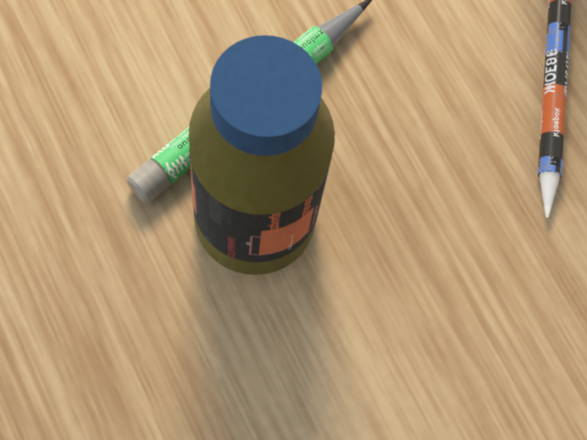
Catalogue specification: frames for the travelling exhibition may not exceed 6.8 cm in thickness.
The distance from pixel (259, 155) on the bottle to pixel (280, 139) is 1.1 cm.
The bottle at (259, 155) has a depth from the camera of 30.2 cm.
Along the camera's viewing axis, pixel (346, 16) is 41.2 cm out.
